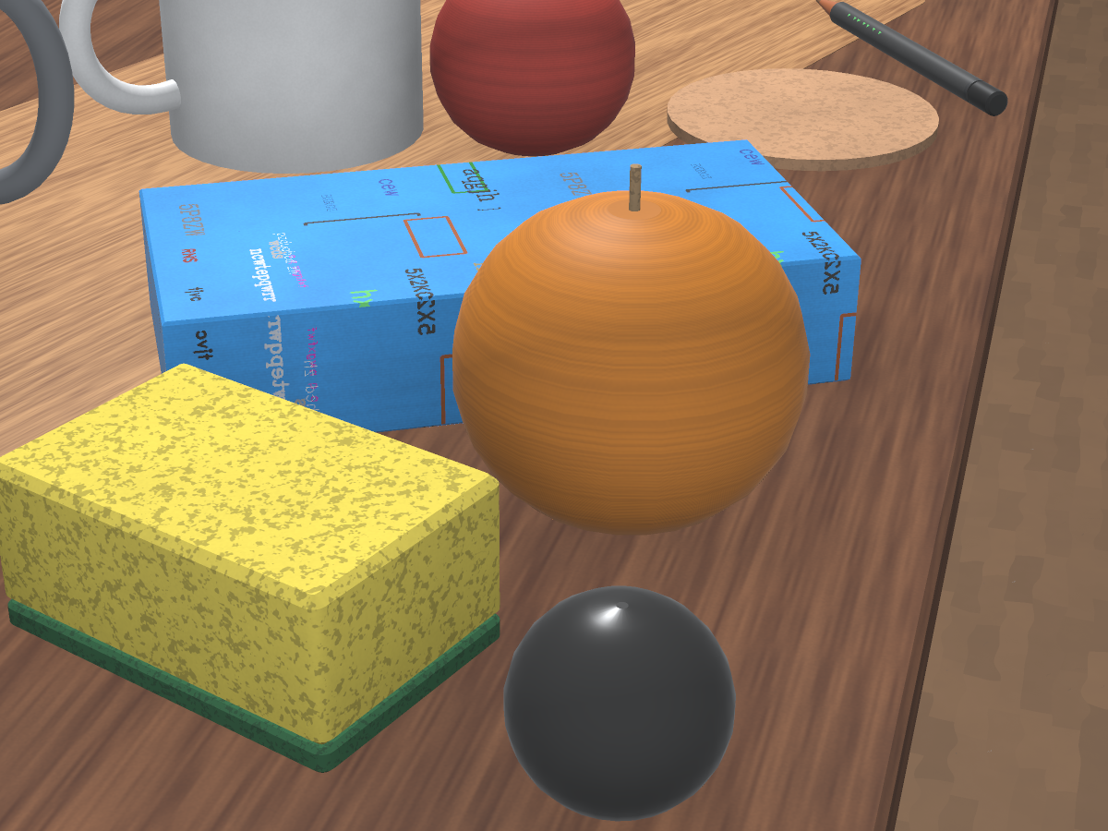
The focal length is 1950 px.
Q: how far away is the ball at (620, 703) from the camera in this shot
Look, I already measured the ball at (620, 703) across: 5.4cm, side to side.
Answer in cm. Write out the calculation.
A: Physical size = 5.4 cm (as stated)
Edge pixels: (504, 703), (735, 703)
Size in pixels = 735 - 504 = 231 px
Distance from the camera = focal length · physical size / size in pixels = 1950 · 5.4 / 231 = 45.6 cm
